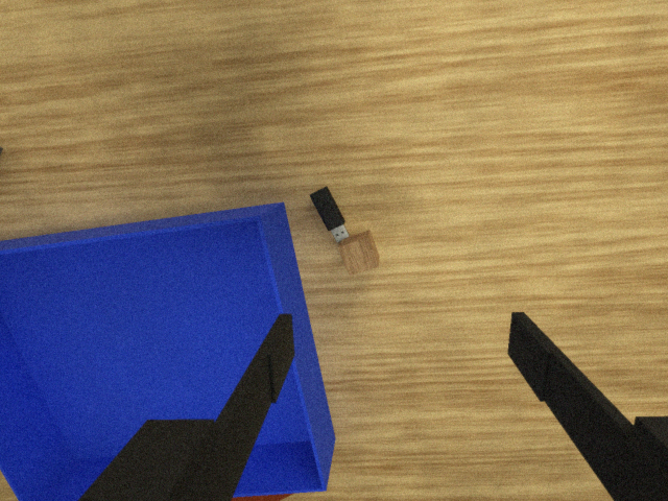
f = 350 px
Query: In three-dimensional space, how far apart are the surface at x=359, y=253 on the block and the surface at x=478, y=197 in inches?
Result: about 4.3 in
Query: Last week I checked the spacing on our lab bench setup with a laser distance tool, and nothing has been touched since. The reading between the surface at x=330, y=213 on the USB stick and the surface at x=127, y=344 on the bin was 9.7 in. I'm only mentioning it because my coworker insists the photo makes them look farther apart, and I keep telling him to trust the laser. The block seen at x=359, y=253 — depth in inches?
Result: about 10.9 in
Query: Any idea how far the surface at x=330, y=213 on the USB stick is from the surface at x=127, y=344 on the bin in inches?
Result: 9.7 in
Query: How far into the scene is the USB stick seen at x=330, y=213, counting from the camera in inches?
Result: about 11.3 in
